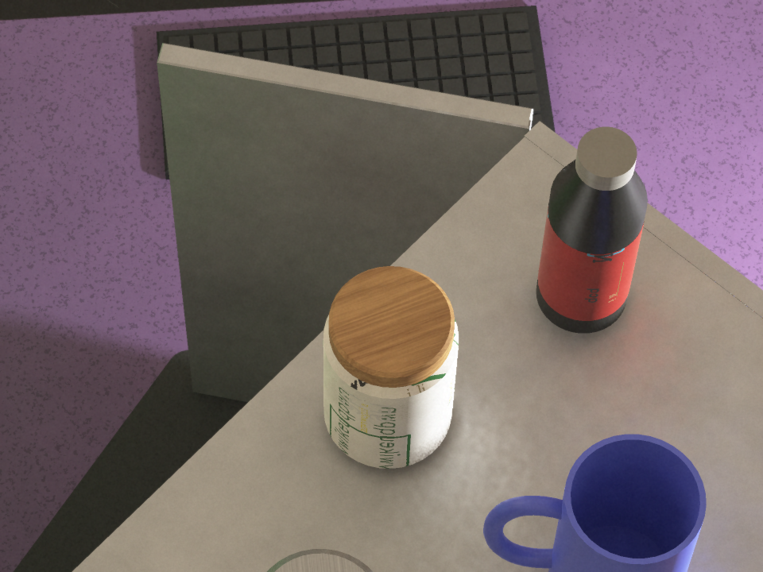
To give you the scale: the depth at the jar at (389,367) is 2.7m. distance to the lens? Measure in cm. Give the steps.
Distance ≈ 270.0 cm (from the question)
No estimate is needed, so the answer is 270.0 cm.
